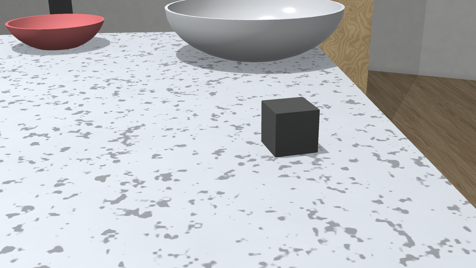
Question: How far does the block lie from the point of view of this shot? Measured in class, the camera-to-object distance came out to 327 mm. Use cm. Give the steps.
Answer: Depth: about 32.7 cm (given)
So the depth is 32.7 cm.
